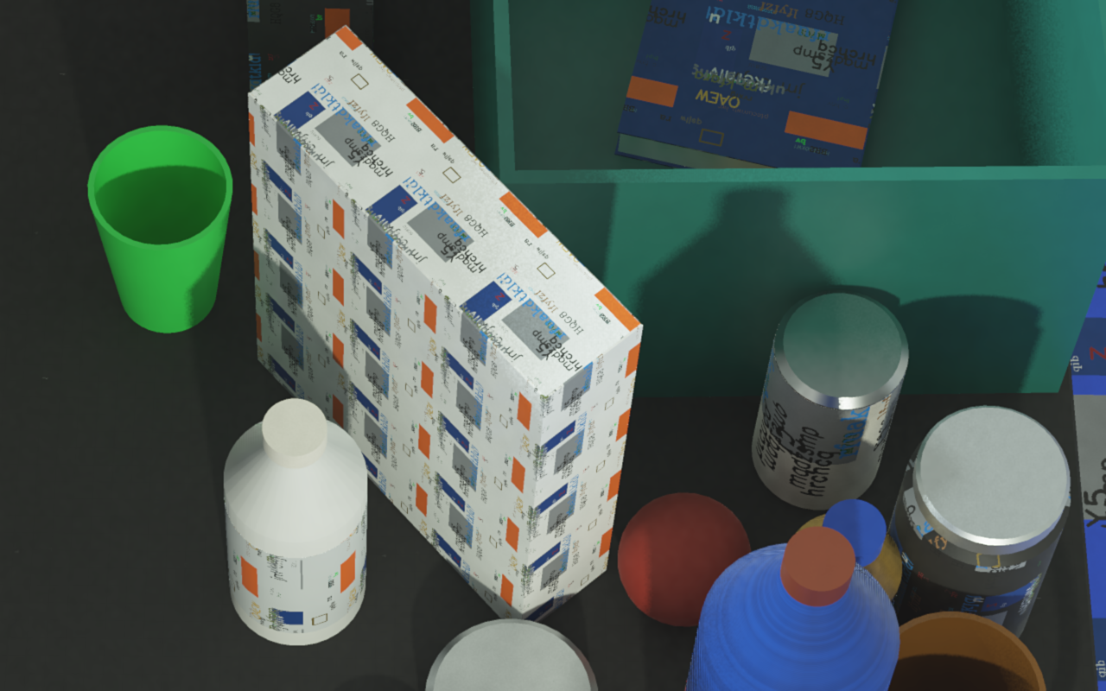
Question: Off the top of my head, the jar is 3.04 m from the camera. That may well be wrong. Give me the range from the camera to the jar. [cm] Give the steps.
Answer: Real size ~ 7.8 cm
Opposite edges: (897, 500), (1055, 547)
Size in pixels = sqrt((1055 - 897)**2 + (547 - 500)**2) = 165 px
Focal length ~ 3840 px
Distance = focal length * real size / size in pixels = 3840 * 7.8 / 165 = 181.5 cm
